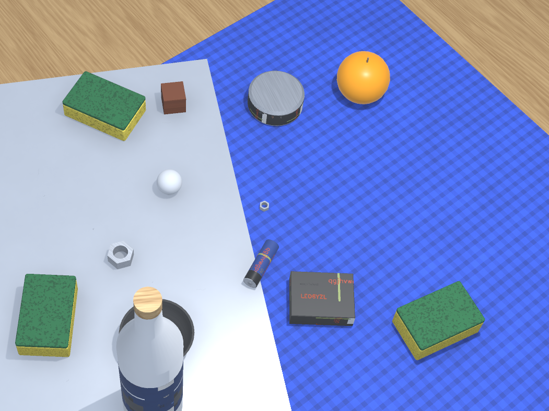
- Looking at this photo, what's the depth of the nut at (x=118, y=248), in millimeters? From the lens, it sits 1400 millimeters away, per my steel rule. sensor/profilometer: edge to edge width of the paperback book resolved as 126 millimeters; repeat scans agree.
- 1400 millimeters
